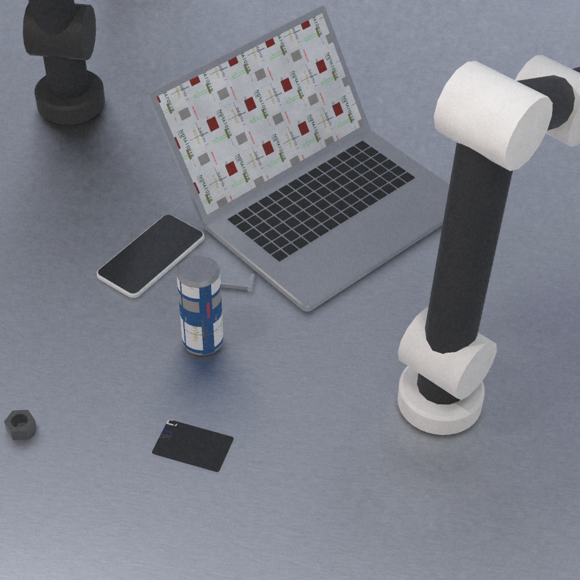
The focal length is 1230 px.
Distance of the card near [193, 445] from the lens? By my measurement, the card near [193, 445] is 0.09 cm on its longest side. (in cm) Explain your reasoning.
0.09 cm can't be right, so I'll go by the picture.
Real size ≈ 8.5 cm
Endpoints: (160, 436), (226, 455)
Size in pixels = √((226 − 160)² + (455 − 436)²) = 69 px
Depth = focal length × real size ÷ size in pixels = 1230 × 8.5 ÷ 69 = 151.5 cm
